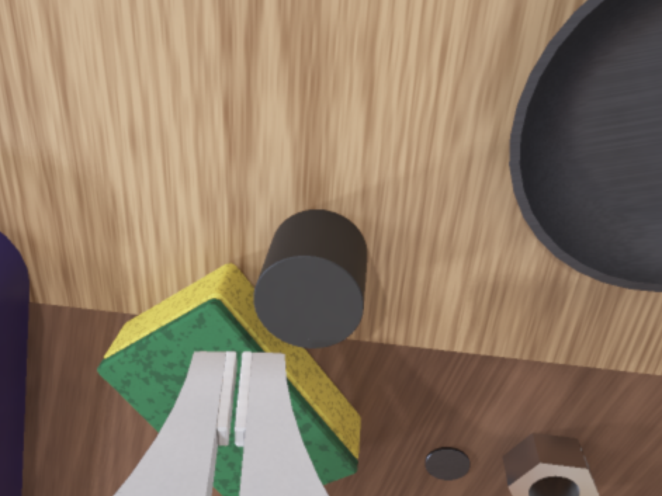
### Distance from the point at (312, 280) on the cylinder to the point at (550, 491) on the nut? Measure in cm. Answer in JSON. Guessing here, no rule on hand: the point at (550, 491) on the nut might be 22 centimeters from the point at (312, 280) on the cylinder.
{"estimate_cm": 15.8}

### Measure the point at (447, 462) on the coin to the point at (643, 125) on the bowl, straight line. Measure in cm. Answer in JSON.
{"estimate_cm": 16.2}

